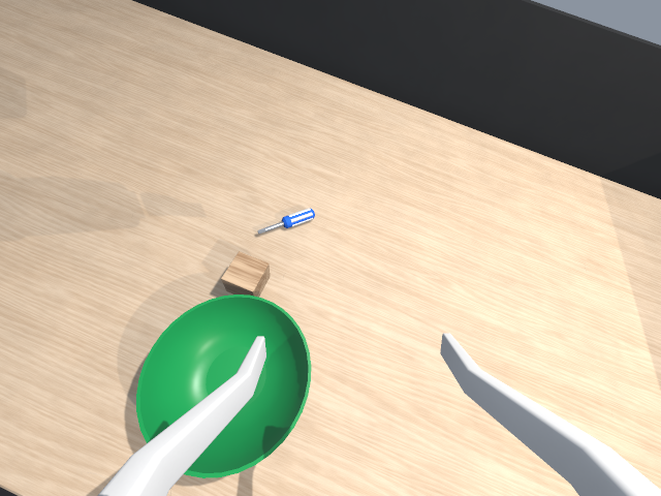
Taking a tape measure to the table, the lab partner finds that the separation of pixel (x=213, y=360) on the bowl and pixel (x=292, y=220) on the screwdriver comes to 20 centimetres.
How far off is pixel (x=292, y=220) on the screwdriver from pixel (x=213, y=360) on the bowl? 20 centimetres.
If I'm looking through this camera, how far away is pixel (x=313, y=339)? Approximately 32.1 centimetres.
